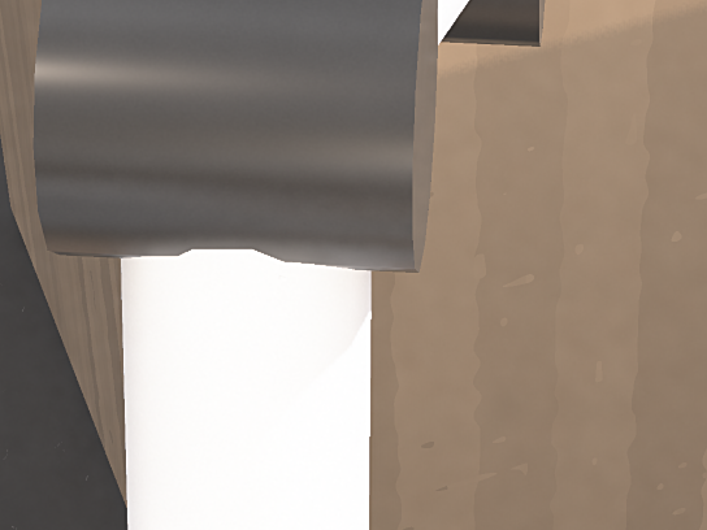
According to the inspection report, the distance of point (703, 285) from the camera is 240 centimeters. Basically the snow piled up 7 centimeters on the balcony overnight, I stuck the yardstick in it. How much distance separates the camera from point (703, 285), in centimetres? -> 240
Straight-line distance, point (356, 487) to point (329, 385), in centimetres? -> 4.2
